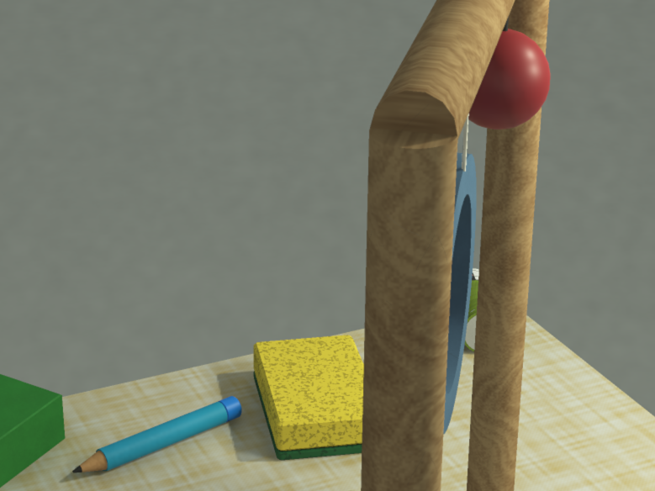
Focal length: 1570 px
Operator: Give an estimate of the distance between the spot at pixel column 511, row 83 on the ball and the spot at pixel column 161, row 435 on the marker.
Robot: 37.6 cm or so.
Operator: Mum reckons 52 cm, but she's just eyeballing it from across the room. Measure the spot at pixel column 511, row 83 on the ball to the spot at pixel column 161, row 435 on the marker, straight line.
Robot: It comes to 37.6 cm.
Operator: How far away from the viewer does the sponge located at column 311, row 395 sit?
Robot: I'd say 94.4 cm.
